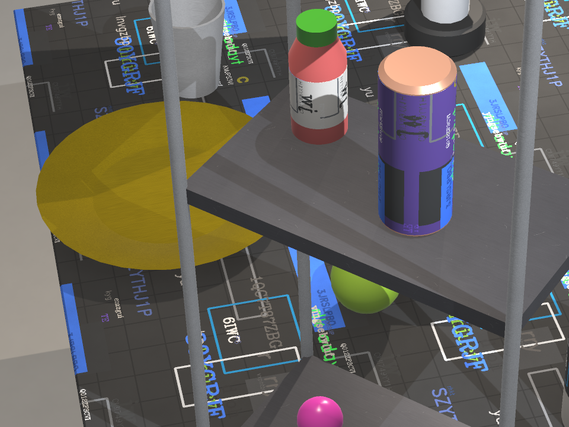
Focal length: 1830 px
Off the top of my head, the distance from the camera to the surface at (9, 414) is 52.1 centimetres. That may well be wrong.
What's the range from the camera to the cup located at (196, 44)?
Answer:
190.5 centimetres
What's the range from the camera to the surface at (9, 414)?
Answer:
287.8 centimetres
